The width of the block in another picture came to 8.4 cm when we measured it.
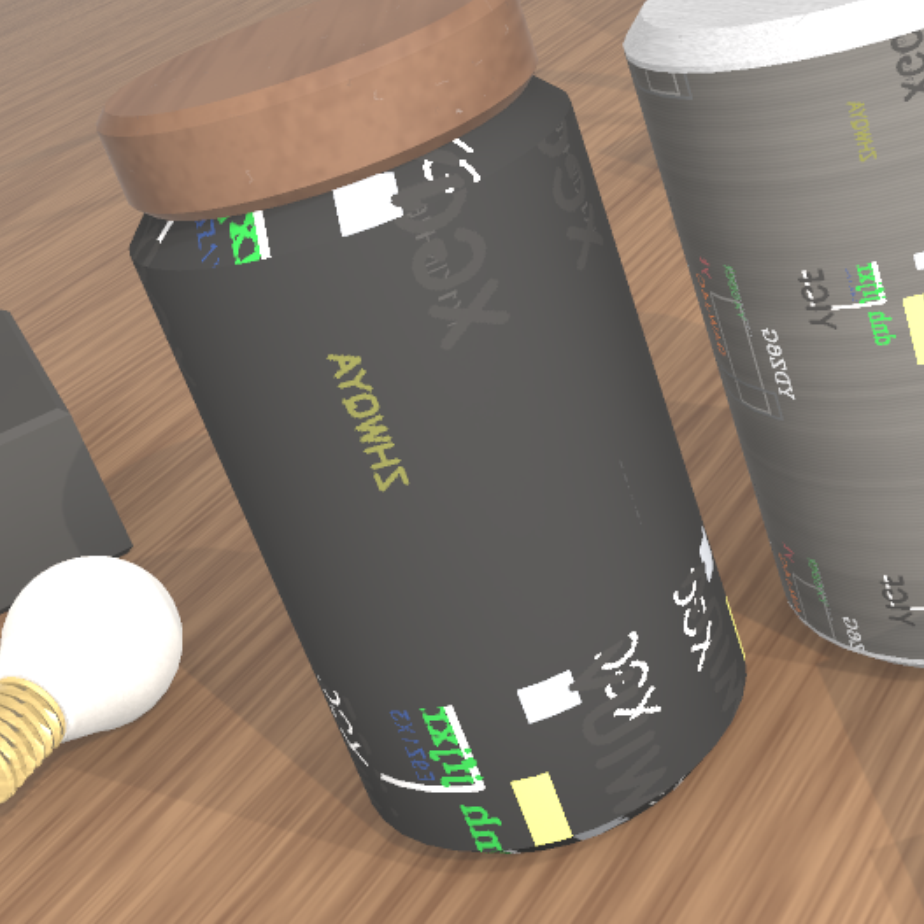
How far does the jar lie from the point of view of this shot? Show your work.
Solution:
True span ≈ 6.3 cm
Edge pixels: (235, 492), (649, 354)
Span in the image = √((649 - 235)² + (492 - 354)²) = 436 px
Focal length ≈ 1640 px
Distance from the camera = focal length × true span / span in the image = 1640 × 6.3 / 436 = 23.7 cm
